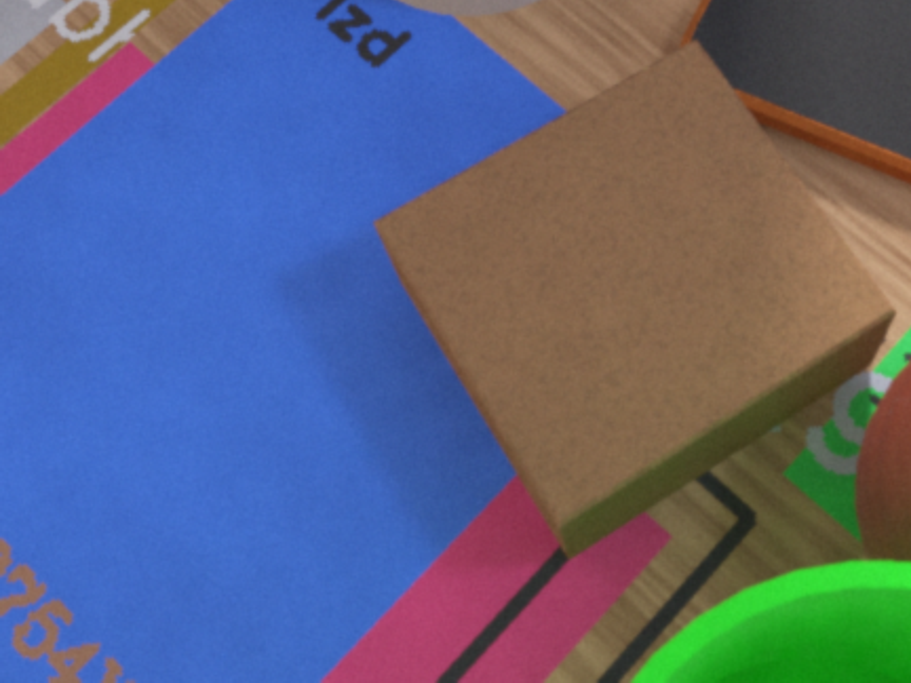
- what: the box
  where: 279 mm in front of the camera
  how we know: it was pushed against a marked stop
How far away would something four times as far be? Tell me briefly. Going by the figure you gave, it's 1116 mm.
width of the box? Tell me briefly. The physical width of the box comes out to 74 mm.
